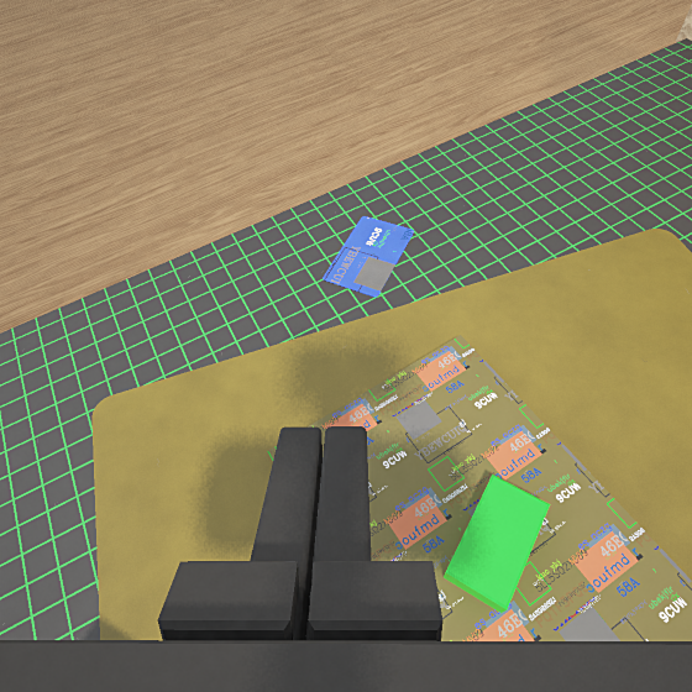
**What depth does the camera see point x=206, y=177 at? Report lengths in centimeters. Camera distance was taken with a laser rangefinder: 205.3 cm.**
205.3 cm.

